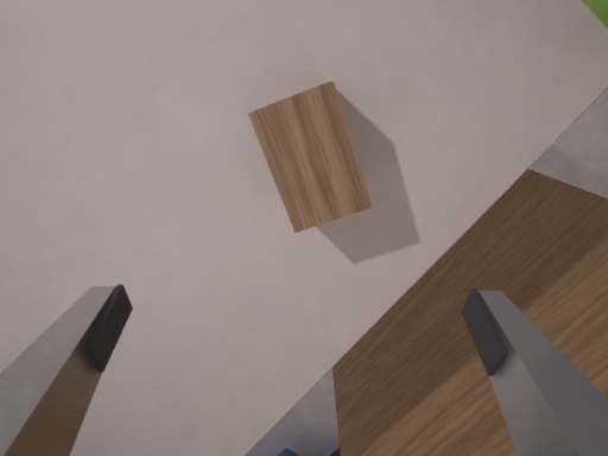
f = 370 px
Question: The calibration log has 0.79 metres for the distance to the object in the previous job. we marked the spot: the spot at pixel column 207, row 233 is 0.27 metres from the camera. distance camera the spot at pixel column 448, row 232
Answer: The camera is 0.27 metres from the spot at pixel column 448, row 232.

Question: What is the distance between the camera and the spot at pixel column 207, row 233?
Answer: That's 0.27 metres.

